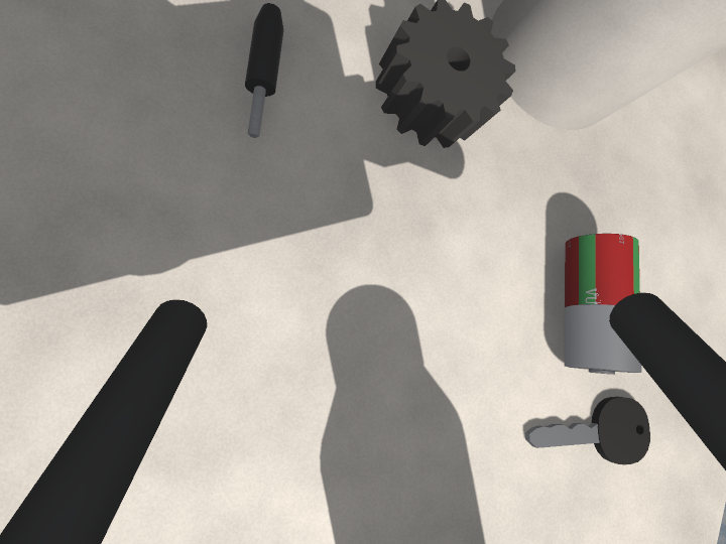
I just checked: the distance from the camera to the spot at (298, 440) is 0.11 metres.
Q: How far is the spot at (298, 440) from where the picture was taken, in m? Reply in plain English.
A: The depth is 0.11 metres.
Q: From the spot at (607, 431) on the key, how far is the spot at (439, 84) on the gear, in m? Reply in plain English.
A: 0.108 metres
